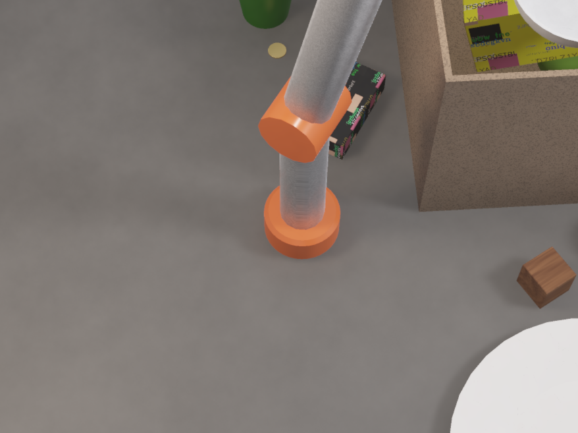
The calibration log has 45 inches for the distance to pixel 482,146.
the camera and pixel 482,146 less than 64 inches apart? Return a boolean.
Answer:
true
